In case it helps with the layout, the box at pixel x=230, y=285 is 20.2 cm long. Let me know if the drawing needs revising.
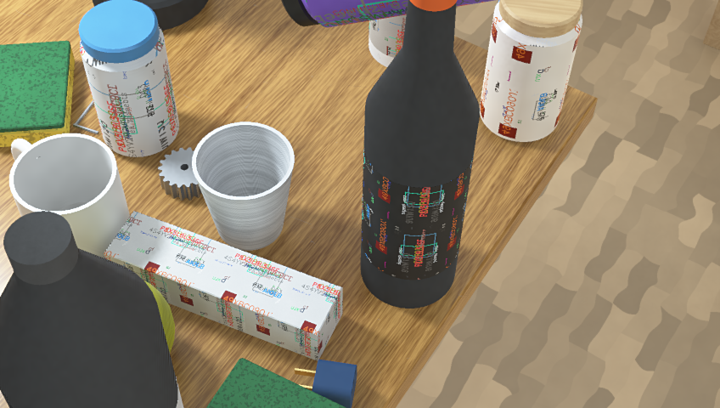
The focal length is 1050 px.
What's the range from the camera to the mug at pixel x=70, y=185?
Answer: 94.3 cm.
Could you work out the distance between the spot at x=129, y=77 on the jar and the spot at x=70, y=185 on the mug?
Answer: 11.4 cm.
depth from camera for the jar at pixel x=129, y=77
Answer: 91.4 cm.
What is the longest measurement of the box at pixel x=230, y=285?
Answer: 20.2 cm.
